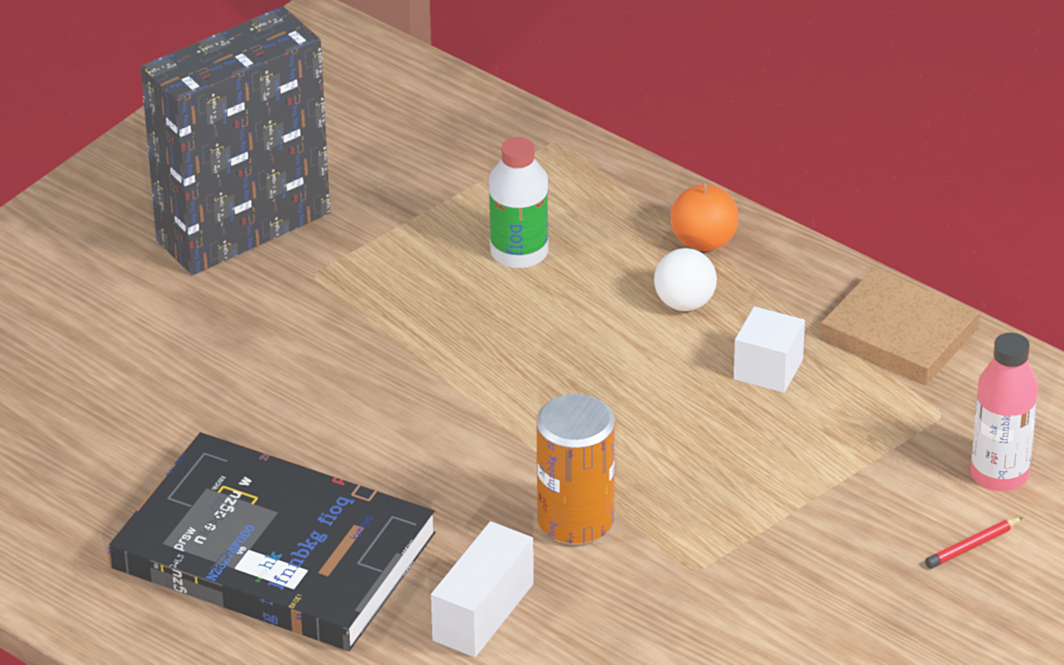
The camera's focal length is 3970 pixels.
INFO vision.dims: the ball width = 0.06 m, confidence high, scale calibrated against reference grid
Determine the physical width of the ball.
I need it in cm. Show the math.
Physical size ≈ 6.0 cm (from the question)
Answer: 6.0 cm
